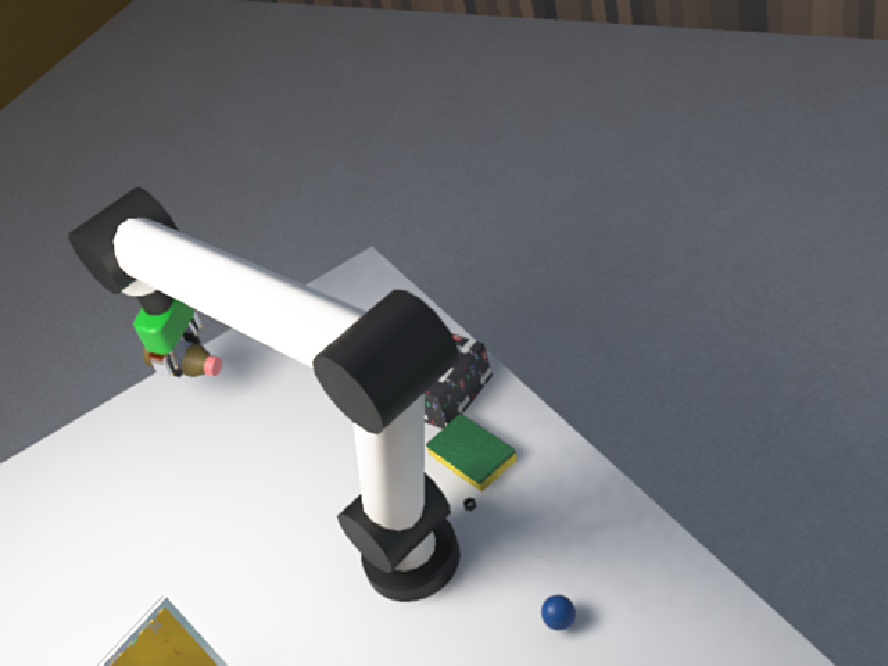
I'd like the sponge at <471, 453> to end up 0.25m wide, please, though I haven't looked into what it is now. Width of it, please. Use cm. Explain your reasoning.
Distance from the camera ≈ 154.1 cm
Edges: (455, 473), (486, 430)
Size in pixels = sqrt((486 - 455)^2 + (473 - 430)^2) = 53 px
Focal length ≈ 1090 px
True size = distance from the camera * size in pixels / focal length = 154.1 * 53 / 1090 = 7.5 cm
